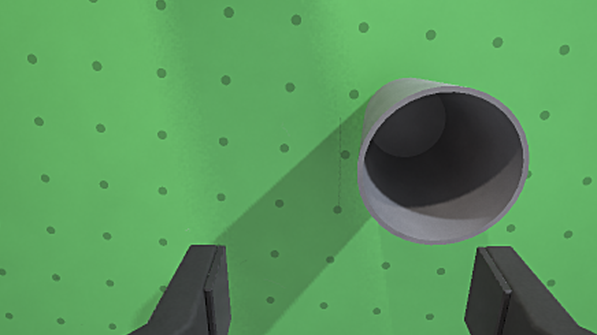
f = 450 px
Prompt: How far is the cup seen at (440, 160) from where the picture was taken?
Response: The distance from the camera to the cup seen at (440, 160) is 32.5 cm.

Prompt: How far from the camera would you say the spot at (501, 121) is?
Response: The z-distance from the camera to the spot at (501, 121) is 24.3 cm.

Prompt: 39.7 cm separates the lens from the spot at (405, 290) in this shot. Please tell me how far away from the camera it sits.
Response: The spot at (405, 290) is at a depth of 39.7 cm.

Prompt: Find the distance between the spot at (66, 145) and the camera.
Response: The depth of the spot at (66, 145) is 36.3 cm.

